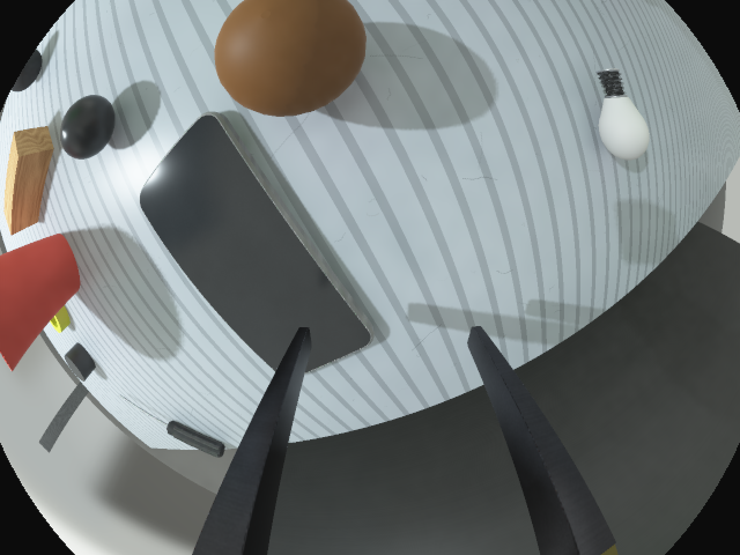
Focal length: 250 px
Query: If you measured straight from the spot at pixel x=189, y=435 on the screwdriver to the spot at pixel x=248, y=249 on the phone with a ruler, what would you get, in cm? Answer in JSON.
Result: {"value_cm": 25.8}
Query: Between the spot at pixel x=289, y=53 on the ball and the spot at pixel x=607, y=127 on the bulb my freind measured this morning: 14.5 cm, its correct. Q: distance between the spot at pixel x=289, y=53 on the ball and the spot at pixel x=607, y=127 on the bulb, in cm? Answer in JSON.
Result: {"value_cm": 14.5}
